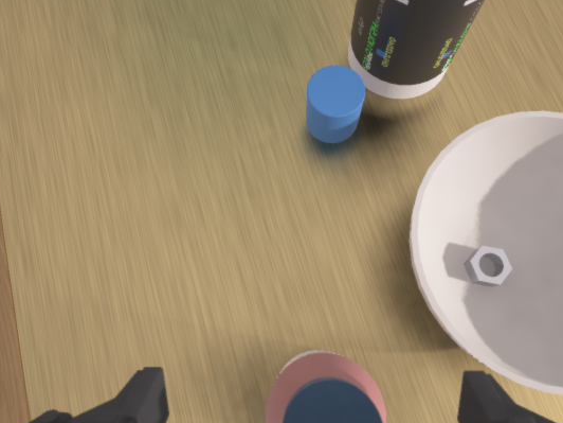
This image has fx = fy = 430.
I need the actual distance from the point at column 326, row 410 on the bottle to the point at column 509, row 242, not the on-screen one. Approximately 6.7 inches
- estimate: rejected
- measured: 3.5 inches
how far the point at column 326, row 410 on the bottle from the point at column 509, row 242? 3.5 inches
